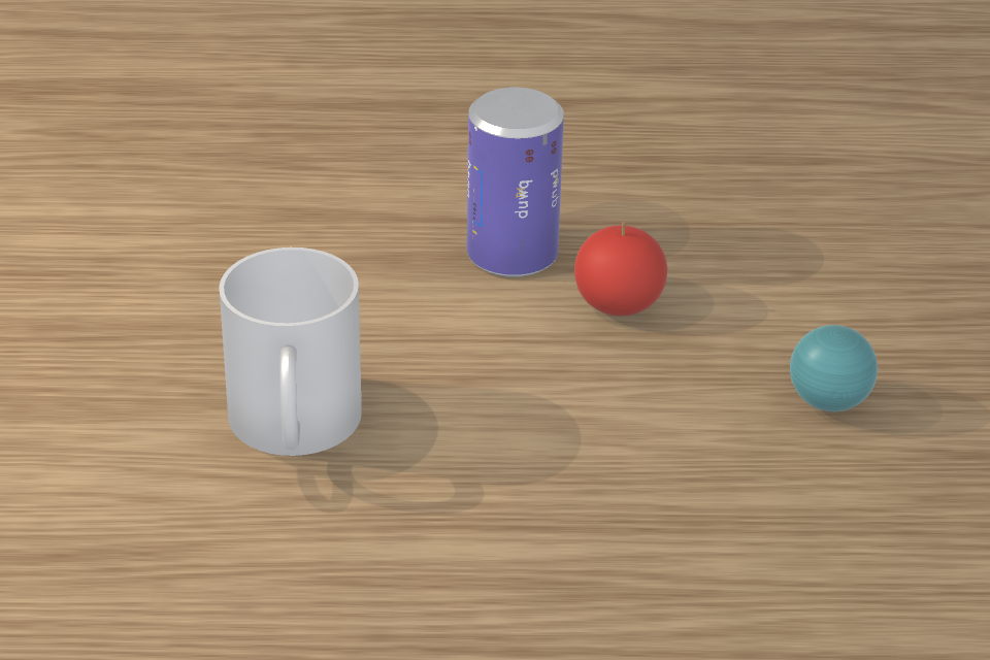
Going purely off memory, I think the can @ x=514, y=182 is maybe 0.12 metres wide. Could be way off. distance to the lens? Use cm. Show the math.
Actual size ≈ 6.5 cm
Edge pixels: (467, 181), (560, 183)
Size in the image = √((560 - 467)² + (183 - 181)²) = 93 px
Focal length ≈ 2160 px
Depth = focal length · actual size / size in the image = 2160 · 6.5 / 93 = 151.0 cm
